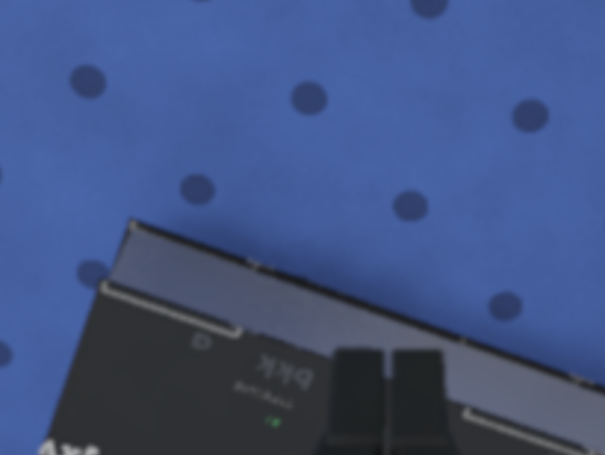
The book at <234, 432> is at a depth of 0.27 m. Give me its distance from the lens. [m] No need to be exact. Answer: 0.27 m
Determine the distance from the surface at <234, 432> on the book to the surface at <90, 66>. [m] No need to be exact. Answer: 0.09 m
